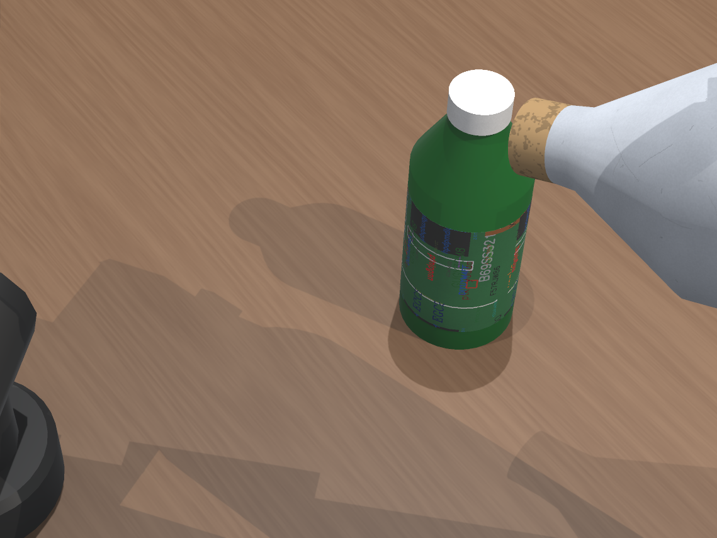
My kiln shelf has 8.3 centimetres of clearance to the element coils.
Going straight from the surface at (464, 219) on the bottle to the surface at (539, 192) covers 16 centimetres.
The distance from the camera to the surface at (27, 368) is 76 centimetres.
